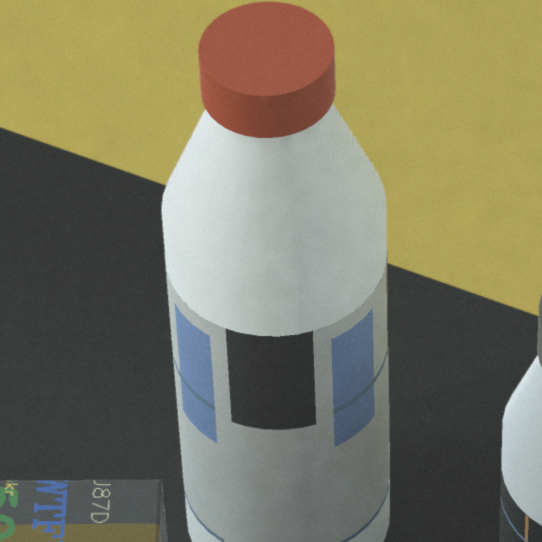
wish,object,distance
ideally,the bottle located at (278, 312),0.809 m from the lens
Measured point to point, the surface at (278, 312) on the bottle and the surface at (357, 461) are 0.065 m apart.
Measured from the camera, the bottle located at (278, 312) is 0.777 m away.
